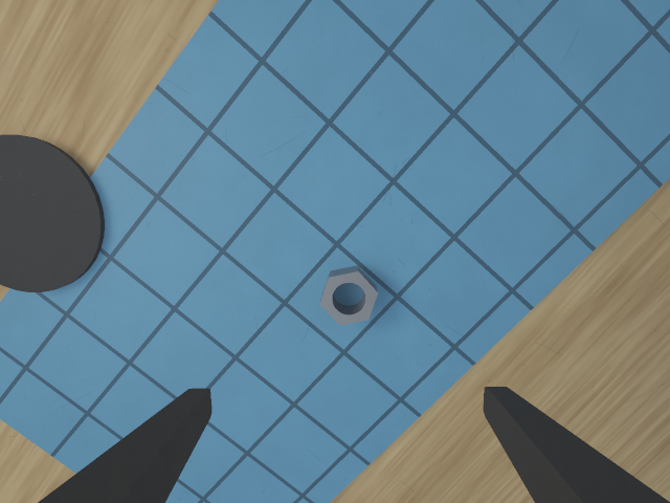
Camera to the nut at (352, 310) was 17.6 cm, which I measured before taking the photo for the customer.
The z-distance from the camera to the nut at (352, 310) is 17.6 cm.
